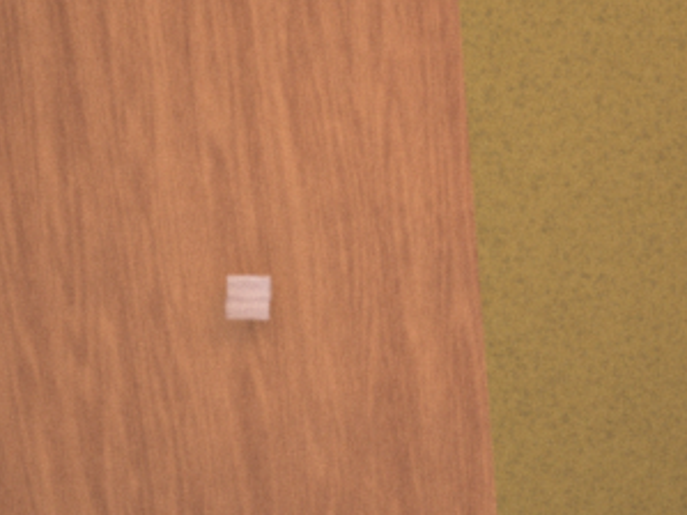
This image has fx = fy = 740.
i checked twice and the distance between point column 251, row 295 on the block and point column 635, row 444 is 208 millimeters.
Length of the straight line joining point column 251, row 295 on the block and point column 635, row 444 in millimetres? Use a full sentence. The distance from point column 251, row 295 on the block to point column 635, row 444 is 208 millimeters.
